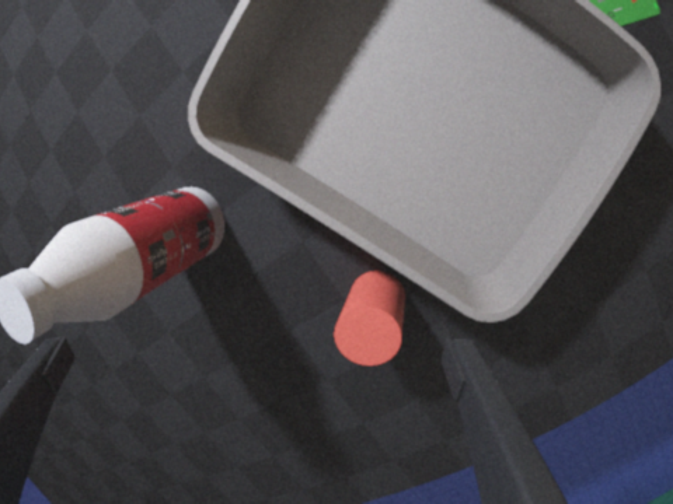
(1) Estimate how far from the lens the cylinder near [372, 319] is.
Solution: About 21.9 centimeters
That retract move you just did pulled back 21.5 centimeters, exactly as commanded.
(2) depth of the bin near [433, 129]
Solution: About 23.6 centimeters
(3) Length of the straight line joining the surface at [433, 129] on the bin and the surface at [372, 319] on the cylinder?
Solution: About 11.8 centimeters
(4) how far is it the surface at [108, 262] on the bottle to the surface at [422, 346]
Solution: About 21 centimeters
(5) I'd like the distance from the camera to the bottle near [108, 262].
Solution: About 16.9 centimeters
